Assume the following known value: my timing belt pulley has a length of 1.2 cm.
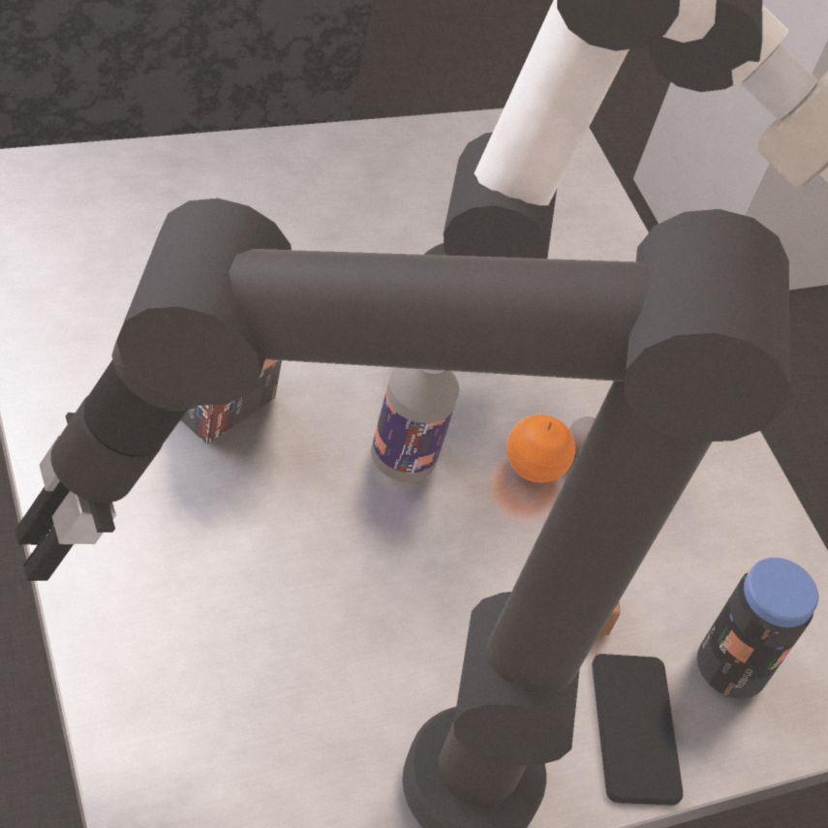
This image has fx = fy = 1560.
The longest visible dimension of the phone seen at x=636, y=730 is 14 cm.
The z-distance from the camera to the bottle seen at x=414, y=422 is 147 cm.
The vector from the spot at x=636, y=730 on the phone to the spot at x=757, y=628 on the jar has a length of 15 cm.
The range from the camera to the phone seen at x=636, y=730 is 140 cm.
